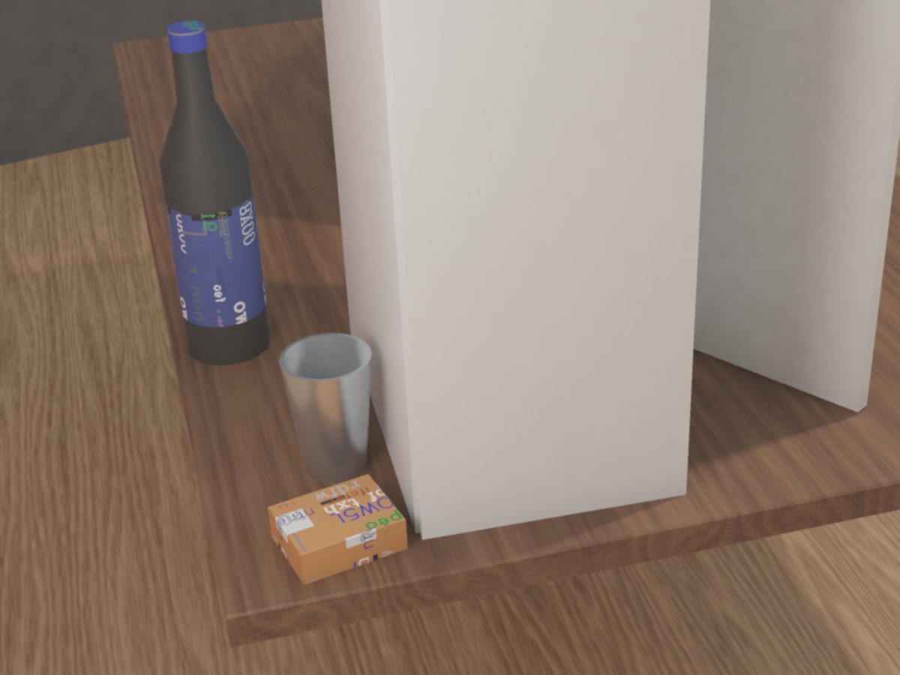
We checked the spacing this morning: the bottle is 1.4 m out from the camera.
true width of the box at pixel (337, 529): 0.1 m
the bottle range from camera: 1.4 m
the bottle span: 0.34 m
